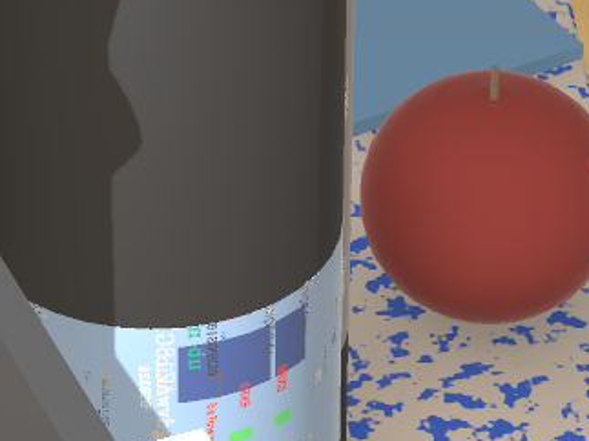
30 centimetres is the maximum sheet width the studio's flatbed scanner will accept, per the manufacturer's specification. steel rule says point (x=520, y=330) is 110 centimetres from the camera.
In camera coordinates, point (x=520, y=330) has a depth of 110 centimetres.
